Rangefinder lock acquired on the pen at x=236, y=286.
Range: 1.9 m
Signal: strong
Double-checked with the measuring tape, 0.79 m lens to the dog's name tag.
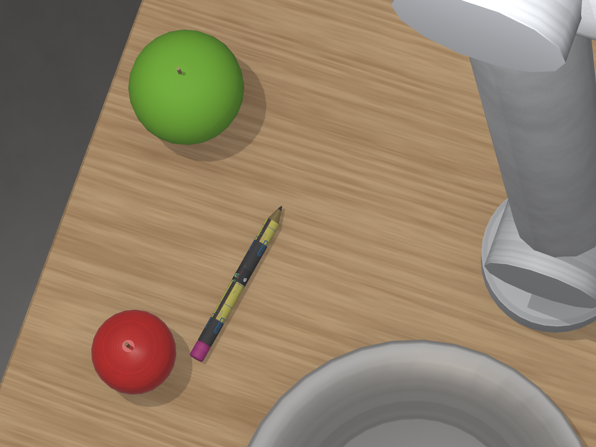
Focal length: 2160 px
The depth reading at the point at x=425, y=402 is 1.87 m.
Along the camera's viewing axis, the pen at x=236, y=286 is 1.9 m out.
